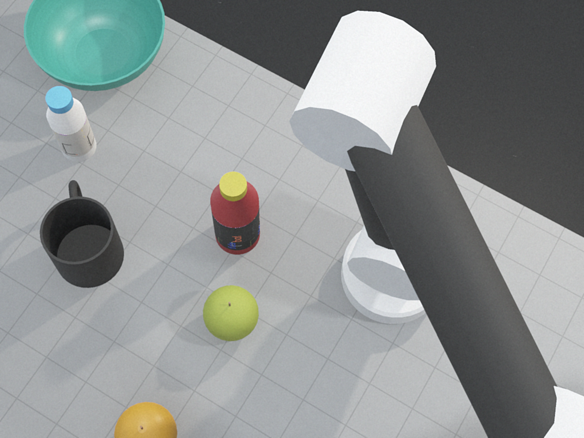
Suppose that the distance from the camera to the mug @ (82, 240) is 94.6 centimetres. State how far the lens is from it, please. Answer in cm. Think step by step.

Distance = 94.6 cm, as given
There's nothing to calculate: the depth is 94.6 cm.
